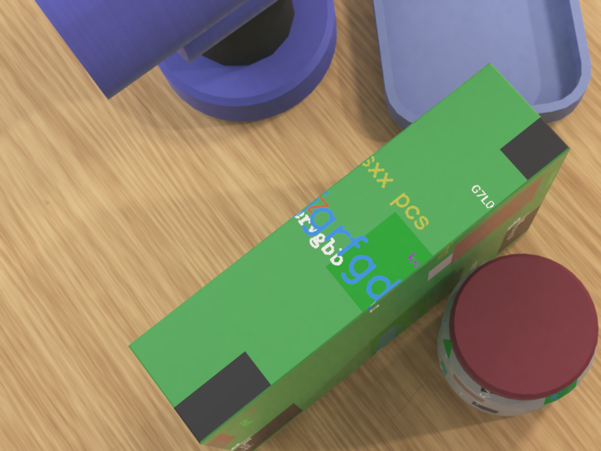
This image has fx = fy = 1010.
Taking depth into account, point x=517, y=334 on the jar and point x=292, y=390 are 11.7 cm apart.
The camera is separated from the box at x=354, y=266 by 46 cm.
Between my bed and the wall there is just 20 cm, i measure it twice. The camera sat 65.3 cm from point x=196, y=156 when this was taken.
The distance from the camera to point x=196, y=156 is 65.3 cm.
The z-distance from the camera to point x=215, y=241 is 63.8 cm.
